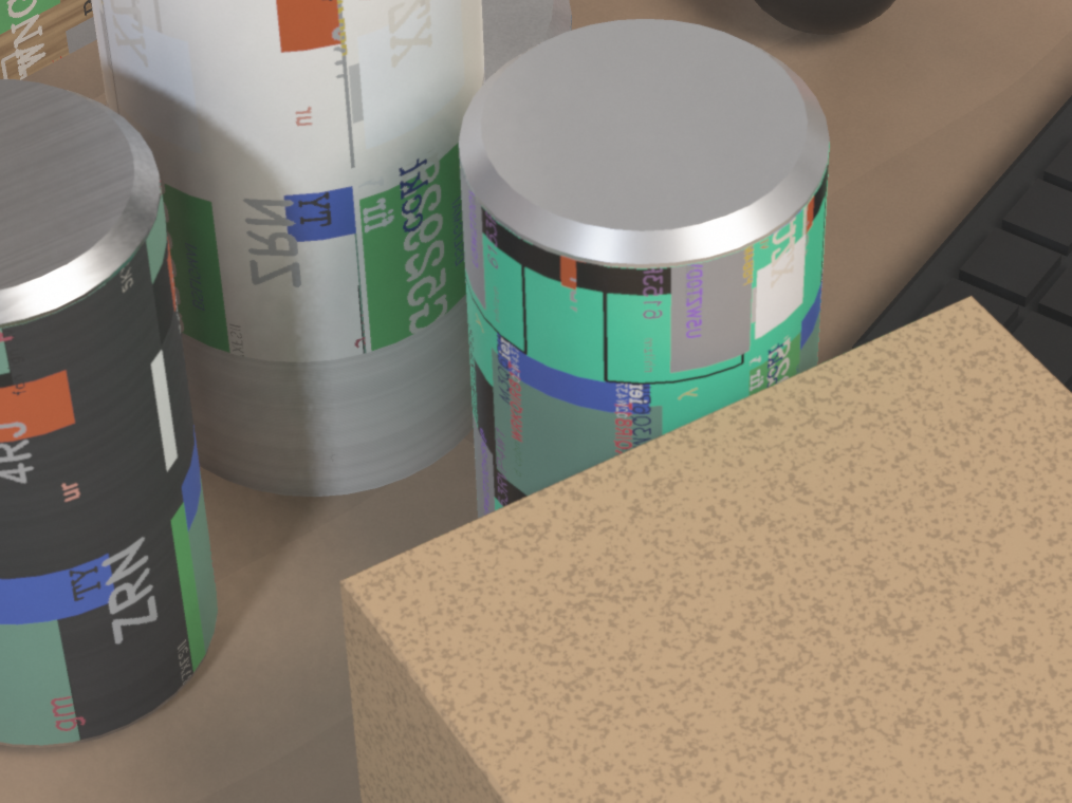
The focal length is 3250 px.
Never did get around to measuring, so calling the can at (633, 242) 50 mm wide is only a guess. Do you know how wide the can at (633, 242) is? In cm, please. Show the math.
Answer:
Depth ≈ 58.5 cm
Opposite edges: (465, 273), (823, 255)
Apparent size = √((823 - 465)² + (273 - 255)²) = 358 px
Real size = depth · apparent size / focal length = 58.5 · 358 / 3250 = 6.4 cm
